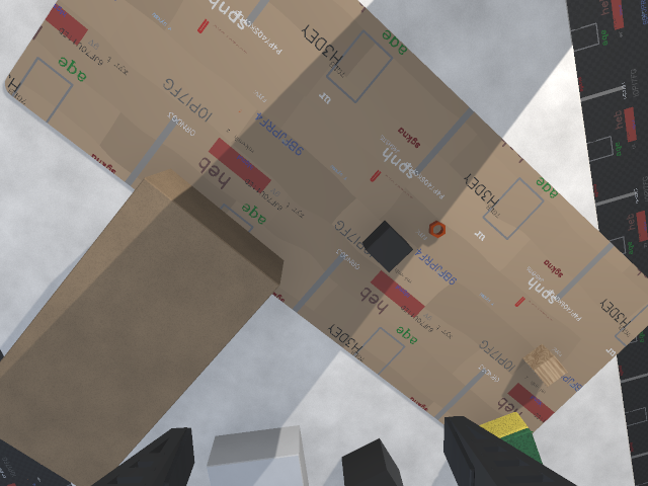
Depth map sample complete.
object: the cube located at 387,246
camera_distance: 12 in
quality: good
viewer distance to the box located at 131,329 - 11 in
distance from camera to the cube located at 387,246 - 12 in
